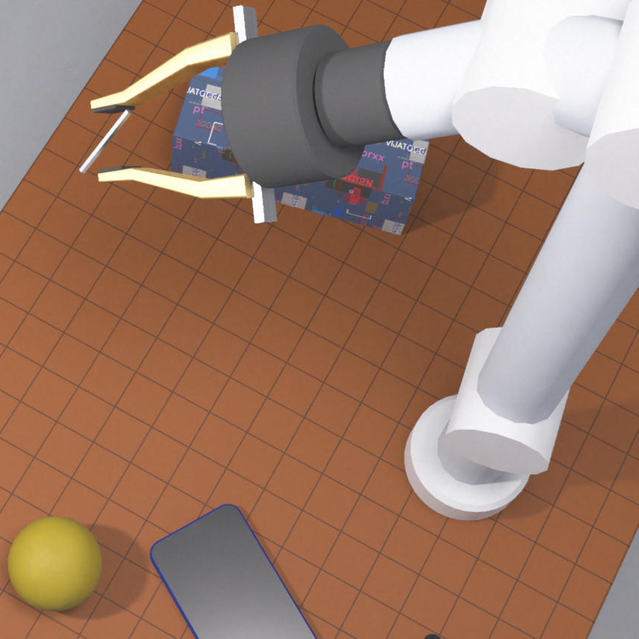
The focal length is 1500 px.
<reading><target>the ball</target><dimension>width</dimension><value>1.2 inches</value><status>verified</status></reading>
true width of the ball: 1.2 inches
